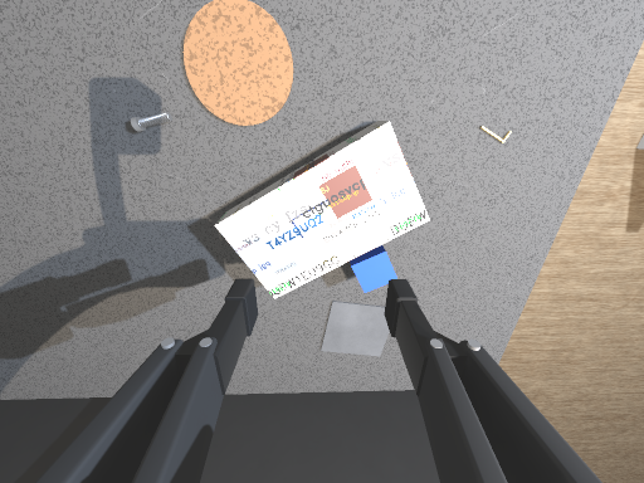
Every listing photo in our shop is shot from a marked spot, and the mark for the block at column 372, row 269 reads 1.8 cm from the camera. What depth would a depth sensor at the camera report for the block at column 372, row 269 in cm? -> 1.8 cm can't be right. It looks like about 29.2 cm.
